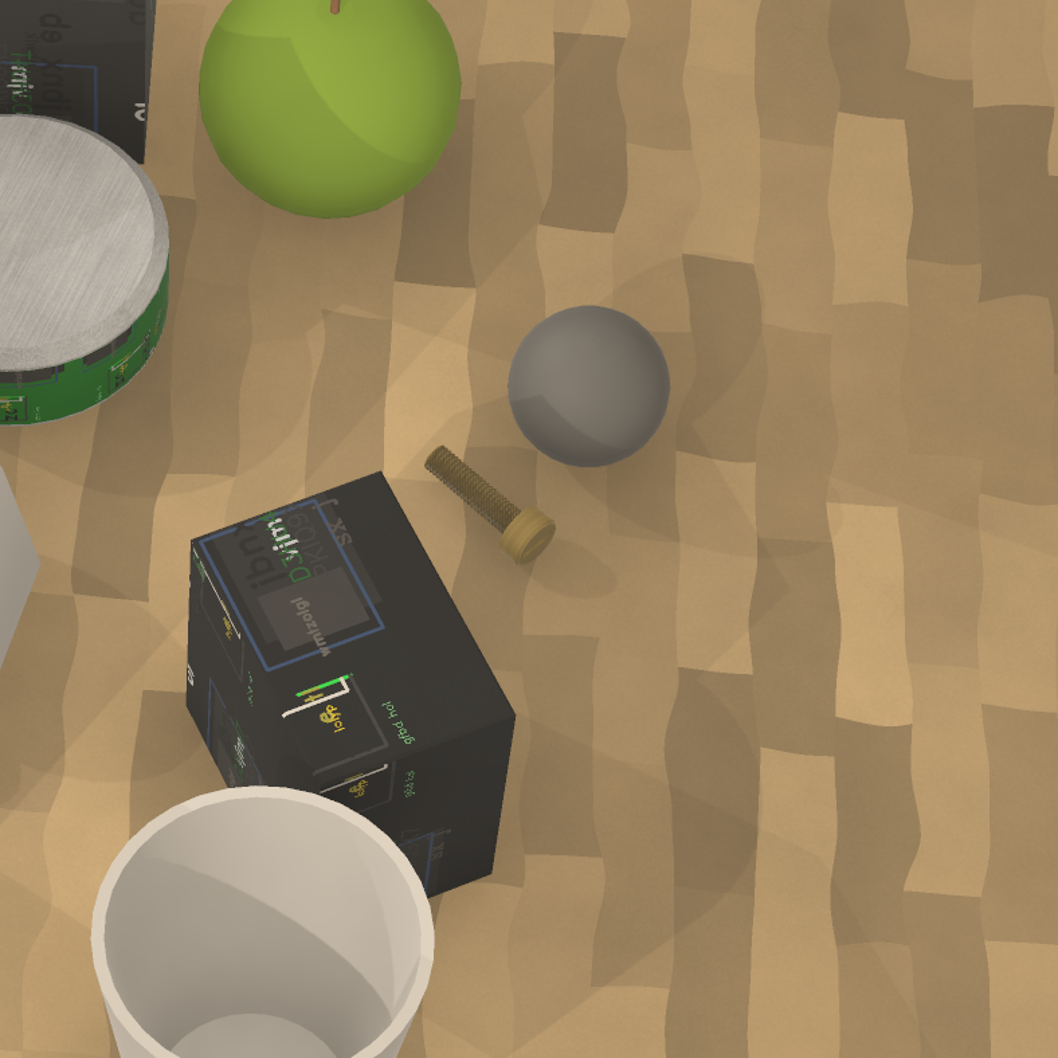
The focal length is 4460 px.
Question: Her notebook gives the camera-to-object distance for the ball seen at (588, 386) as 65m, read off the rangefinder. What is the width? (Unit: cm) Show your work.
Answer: 65m can't be right, so I'll go by the picture.
Depth: about 117.0 cm
Endpoints: (508, 386), (669, 386)
Size in the image = 669 - 508 = 161 px
Actual size = depth * size in the image / focal length = 117.0 * 161 / 4460 = 4.2 cm
